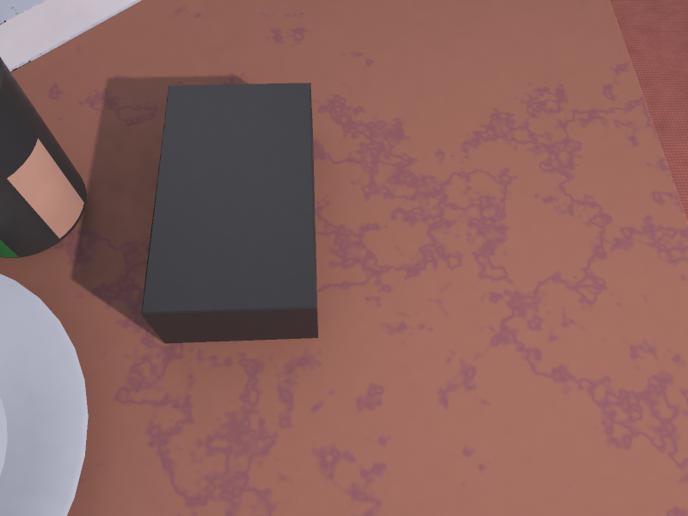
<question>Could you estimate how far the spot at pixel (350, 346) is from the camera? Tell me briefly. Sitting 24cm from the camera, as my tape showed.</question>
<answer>The z-distance from the camera to the spot at pixel (350, 346) is 24cm.</answer>
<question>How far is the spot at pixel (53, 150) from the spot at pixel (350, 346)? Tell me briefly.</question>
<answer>The distance from the spot at pixel (53, 150) to the spot at pixel (350, 346) is 14.4cm.</answer>
